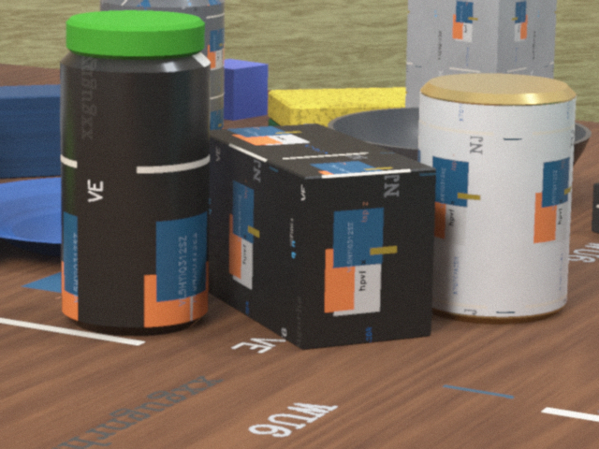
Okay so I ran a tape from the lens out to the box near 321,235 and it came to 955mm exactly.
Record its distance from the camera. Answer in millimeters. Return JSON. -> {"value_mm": 955}
